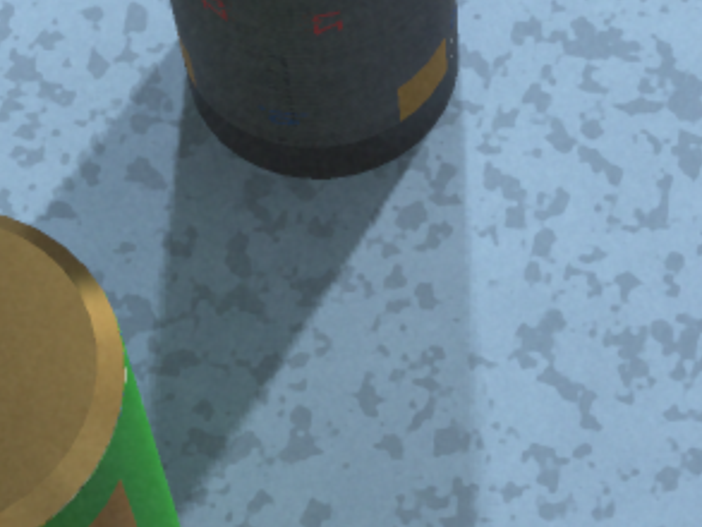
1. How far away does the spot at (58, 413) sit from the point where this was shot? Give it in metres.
About 0.501 metres.
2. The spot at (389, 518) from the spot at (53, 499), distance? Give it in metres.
About 0.136 metres.
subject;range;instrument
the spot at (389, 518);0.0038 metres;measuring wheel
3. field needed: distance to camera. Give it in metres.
That 0.0038 metres doesn't fit this picture. I'd estimate 0.62 metres.
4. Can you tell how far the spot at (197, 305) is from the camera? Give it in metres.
About 0.643 metres.
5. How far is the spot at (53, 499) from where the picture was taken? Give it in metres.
About 0.497 metres.
